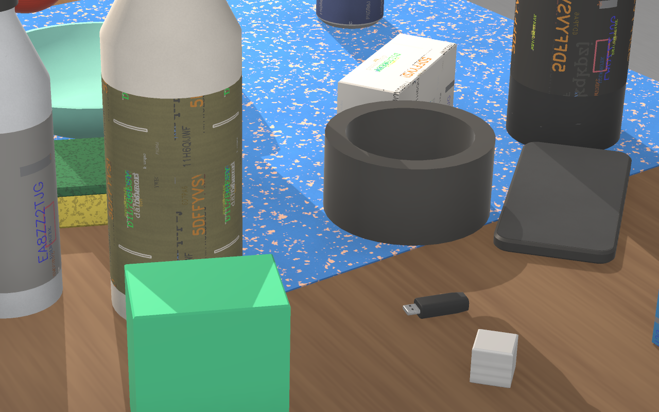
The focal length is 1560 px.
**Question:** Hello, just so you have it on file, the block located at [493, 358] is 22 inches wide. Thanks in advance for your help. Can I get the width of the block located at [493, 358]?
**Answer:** 22 inches can't be right. It looks like about 0.8 inches.

